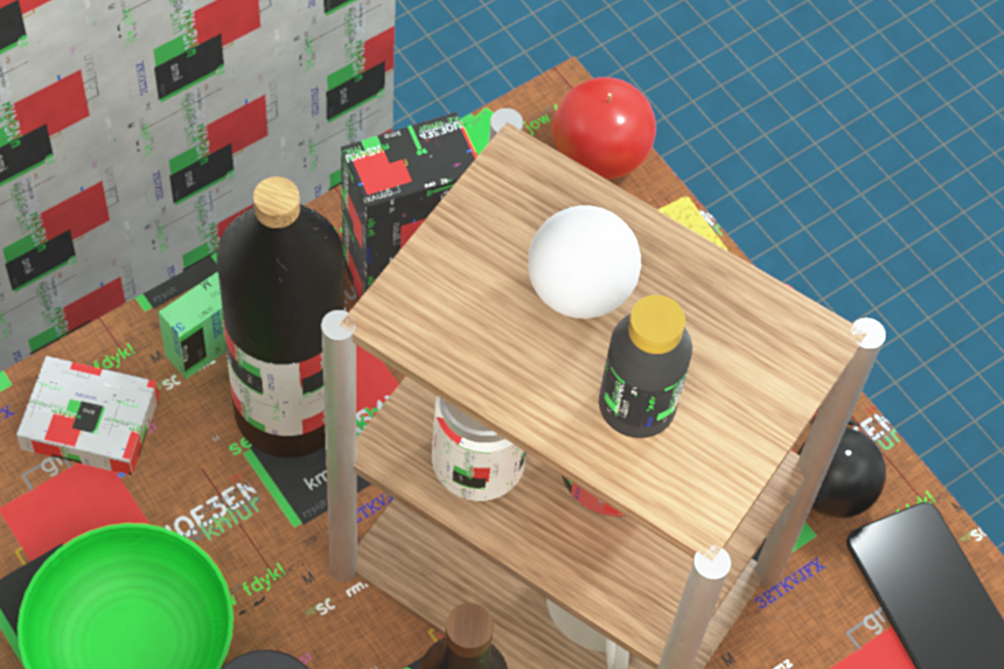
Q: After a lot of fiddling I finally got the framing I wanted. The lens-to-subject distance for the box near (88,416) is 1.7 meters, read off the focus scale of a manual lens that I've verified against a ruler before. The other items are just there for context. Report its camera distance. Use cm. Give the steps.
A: Depth ≈ 170.0 cm (as stated)
So the depth is 170.0 cm.
